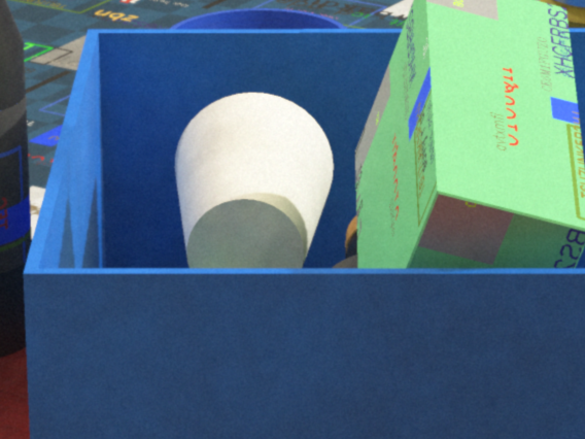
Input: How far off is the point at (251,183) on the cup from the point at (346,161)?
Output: approx. 0.13 metres
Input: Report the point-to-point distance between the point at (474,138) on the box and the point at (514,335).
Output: approx. 0.08 metres
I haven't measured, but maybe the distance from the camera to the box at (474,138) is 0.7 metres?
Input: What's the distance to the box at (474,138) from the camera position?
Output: approx. 1.43 metres
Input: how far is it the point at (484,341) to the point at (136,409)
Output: approx. 0.14 metres
